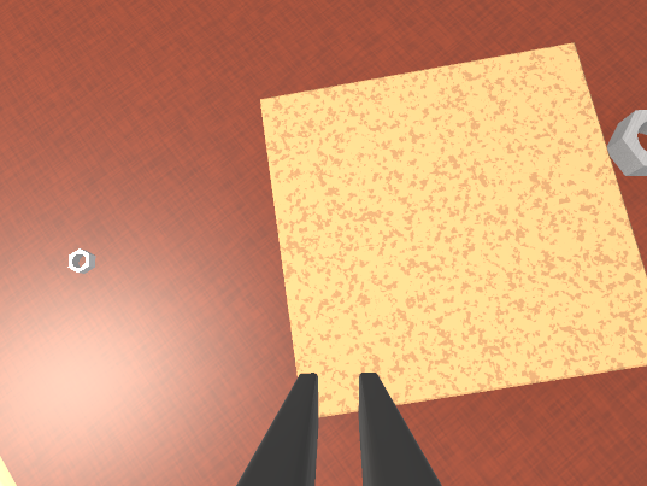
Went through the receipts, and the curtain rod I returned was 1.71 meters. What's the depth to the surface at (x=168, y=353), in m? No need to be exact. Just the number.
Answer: 0.2
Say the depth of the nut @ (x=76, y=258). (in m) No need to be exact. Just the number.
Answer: 0.21
